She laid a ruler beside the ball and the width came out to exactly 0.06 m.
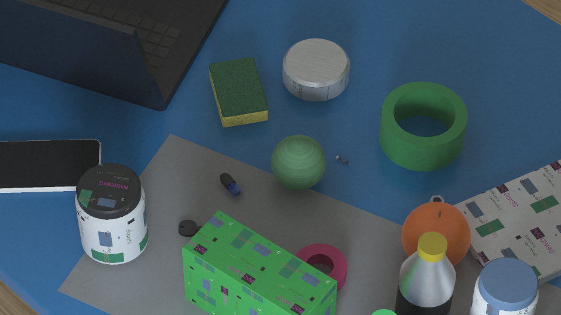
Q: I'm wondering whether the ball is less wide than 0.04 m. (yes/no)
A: No
